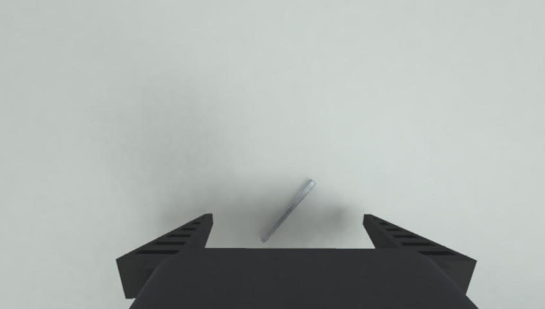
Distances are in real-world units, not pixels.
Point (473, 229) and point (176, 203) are 22.6cm apart.
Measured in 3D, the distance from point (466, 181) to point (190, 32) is 23.5cm.
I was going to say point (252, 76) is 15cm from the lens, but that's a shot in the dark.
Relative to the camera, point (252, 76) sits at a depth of 16cm.
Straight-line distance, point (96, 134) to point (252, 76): 13.3cm.
